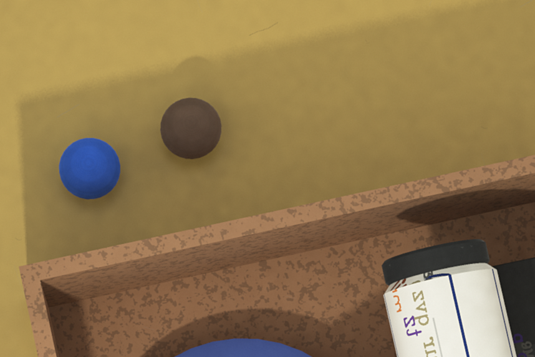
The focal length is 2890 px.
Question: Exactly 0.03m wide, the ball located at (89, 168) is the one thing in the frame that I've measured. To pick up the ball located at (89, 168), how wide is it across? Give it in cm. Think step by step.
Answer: Real size = 3.0 cm (from the question)
There's nothing to calculate: the width is 3.0 cm.
